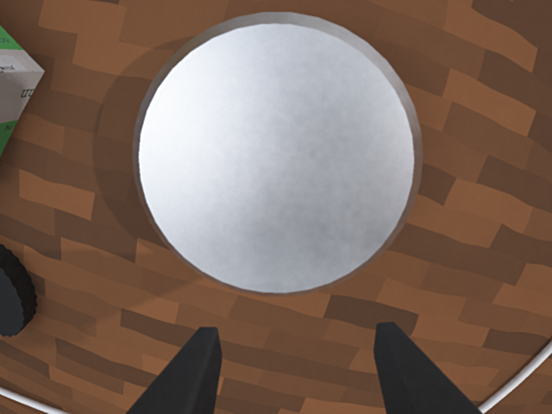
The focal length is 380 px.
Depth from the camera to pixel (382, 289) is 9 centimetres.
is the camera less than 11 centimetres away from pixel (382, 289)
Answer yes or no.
yes
